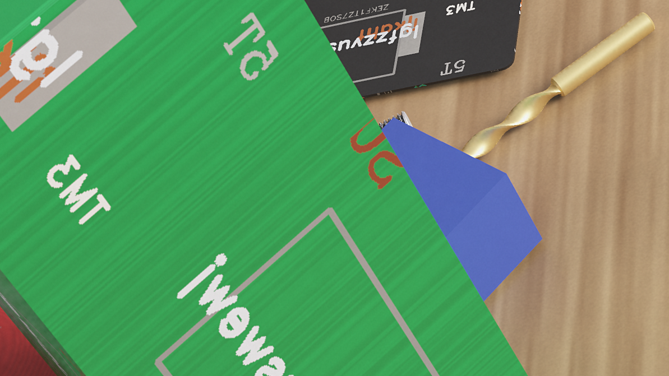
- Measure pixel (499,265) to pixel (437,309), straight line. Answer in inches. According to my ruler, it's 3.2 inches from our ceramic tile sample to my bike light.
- 5 inches.
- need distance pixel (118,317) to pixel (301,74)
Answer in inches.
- 2 inches.
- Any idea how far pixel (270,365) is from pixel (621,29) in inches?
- 8.4 inches.
